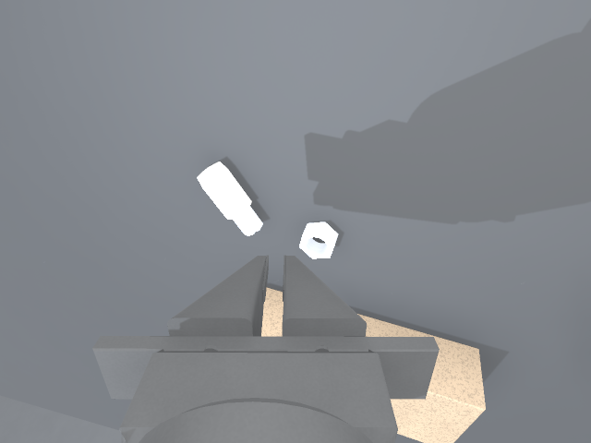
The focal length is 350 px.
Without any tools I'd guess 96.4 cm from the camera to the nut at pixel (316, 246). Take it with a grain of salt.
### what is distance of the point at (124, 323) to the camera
I'd estimate 36.1 cm.

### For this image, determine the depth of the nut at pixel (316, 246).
Looks like 21.2 cm.

